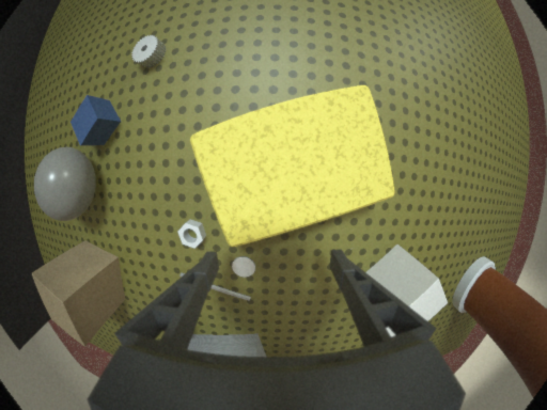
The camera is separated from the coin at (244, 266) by 166 mm.
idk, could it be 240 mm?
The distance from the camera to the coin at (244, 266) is 166 mm.
